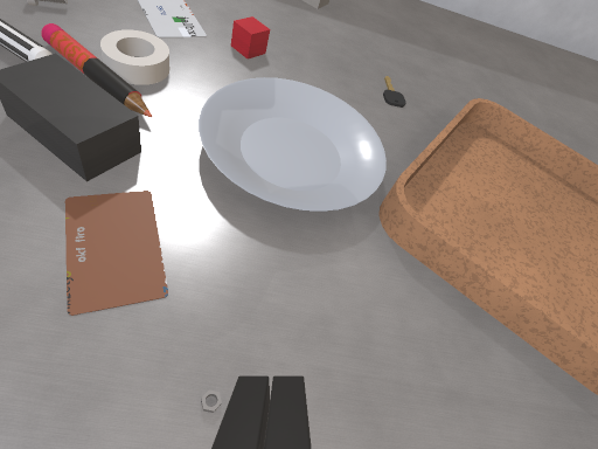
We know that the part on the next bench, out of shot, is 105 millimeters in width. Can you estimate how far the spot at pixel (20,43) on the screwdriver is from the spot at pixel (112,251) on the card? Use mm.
209

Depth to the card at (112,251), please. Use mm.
236

